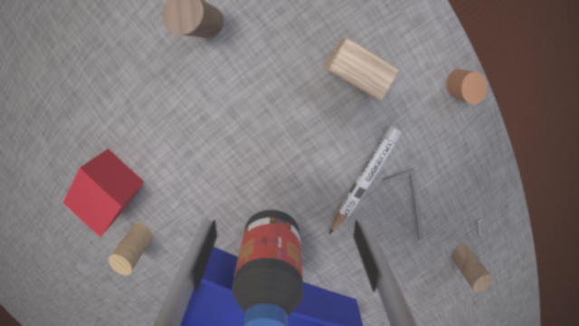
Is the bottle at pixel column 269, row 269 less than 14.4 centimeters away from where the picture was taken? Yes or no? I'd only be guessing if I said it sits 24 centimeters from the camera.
no
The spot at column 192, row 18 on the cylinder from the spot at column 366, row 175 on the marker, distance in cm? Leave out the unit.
18.5
